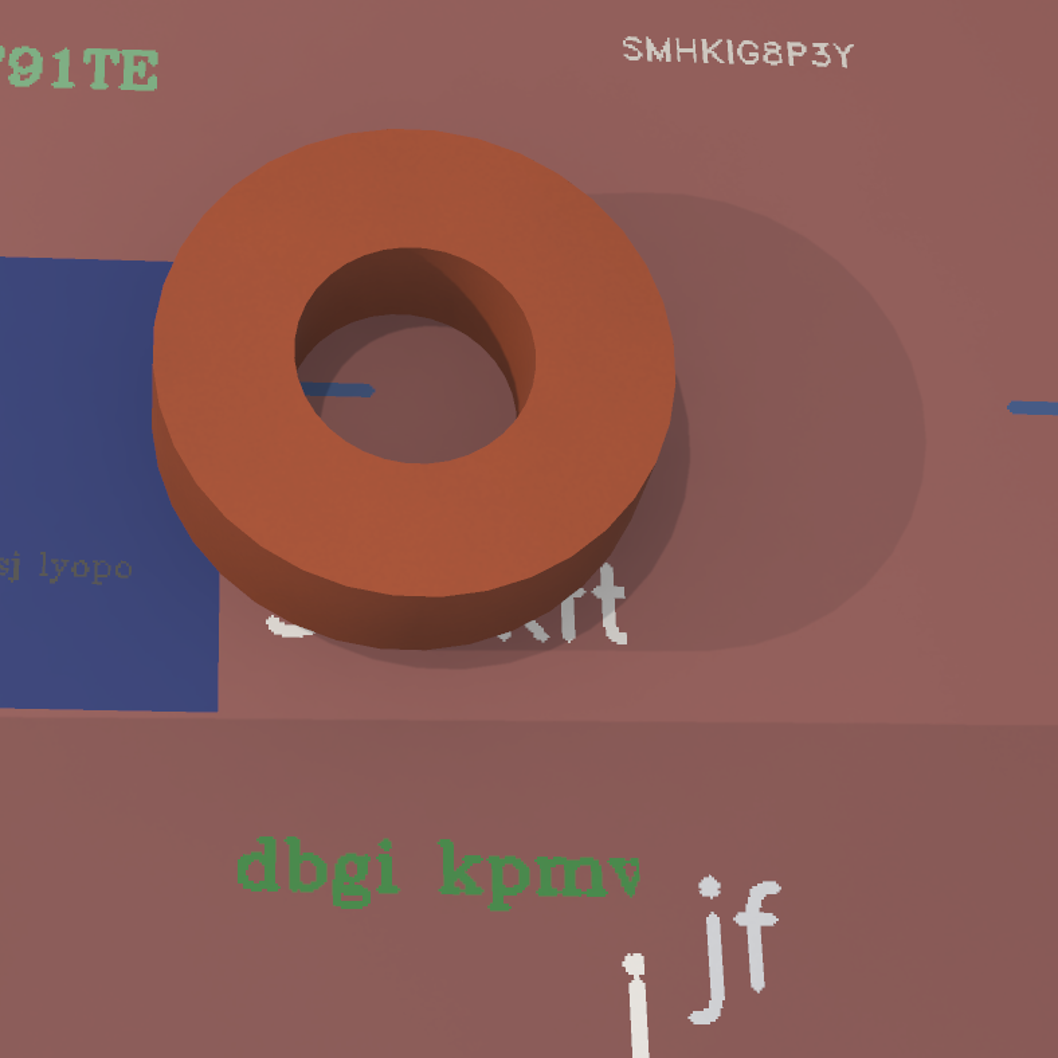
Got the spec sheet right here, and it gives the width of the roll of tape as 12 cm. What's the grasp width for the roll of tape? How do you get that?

Real size: about 12.0 cm (your figure)
So the width is 12.0 cm.
